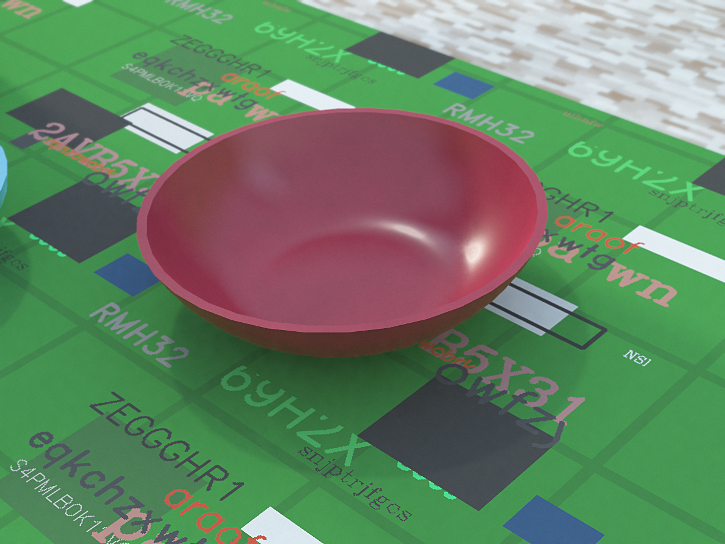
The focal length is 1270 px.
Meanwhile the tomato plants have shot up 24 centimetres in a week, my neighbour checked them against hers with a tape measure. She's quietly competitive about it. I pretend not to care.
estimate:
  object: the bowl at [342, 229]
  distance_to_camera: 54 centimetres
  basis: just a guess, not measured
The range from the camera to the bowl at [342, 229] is 43 centimetres.
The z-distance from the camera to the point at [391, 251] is 42 centimetres.
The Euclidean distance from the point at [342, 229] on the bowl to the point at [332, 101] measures 10 centimetres.
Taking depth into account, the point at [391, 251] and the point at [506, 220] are 4 centimetres apart.
